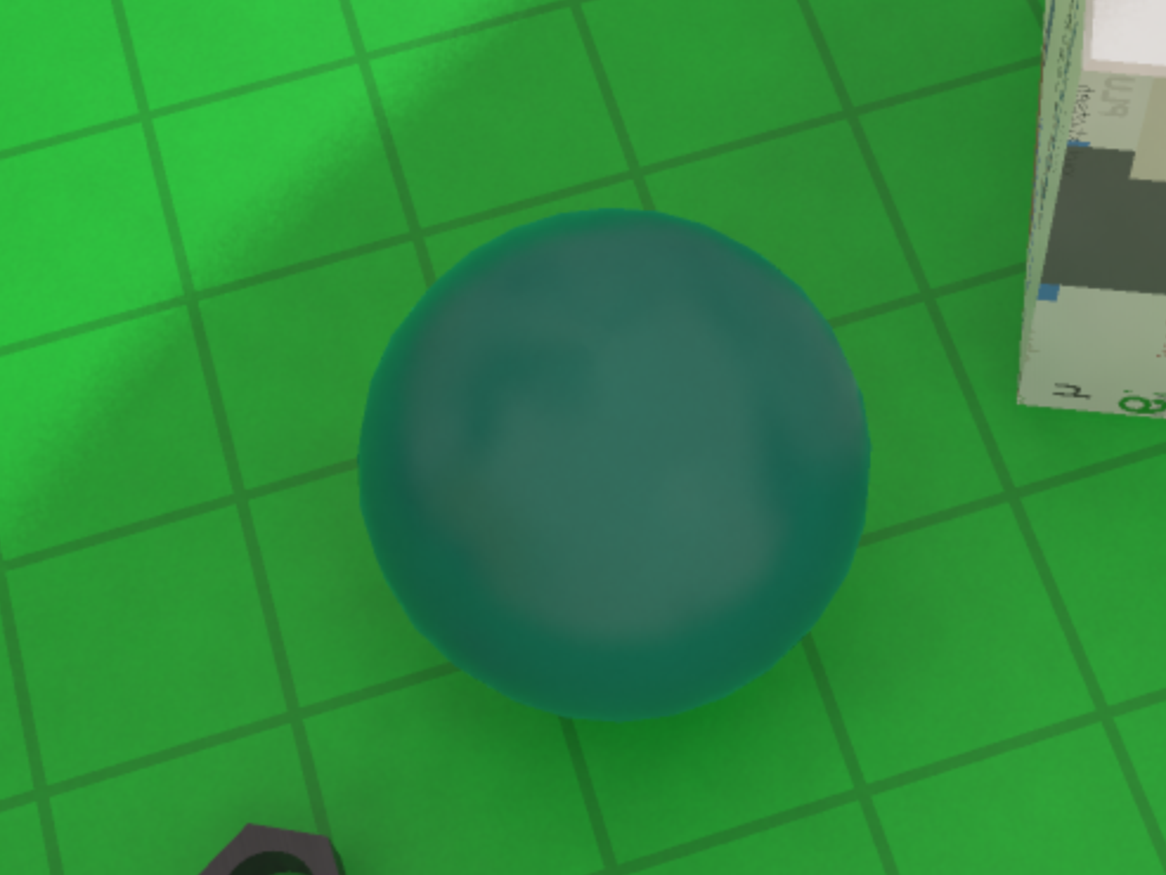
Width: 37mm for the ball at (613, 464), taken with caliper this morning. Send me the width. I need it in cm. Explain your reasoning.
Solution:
True span ≈ 3.7 cm (from the question)
Answer: 3.7 cm
